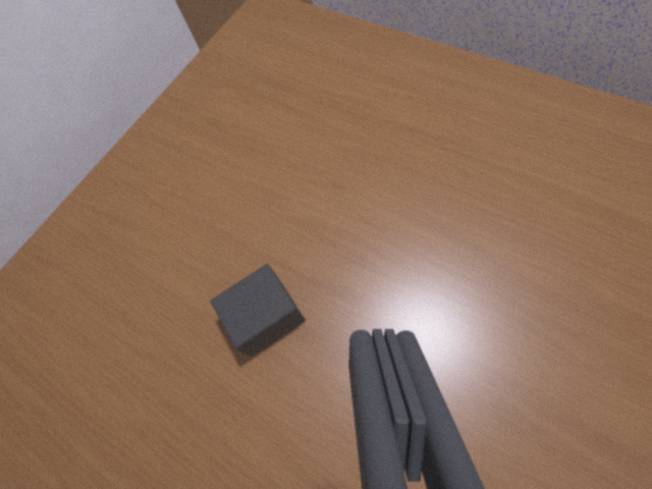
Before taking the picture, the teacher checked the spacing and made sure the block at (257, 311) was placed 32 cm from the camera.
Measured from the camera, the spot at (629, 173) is 37.4 cm away.
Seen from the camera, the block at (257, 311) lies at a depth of 32 cm.
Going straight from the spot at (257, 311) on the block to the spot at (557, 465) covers 25.2 cm.
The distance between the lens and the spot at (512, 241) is 36.2 cm.
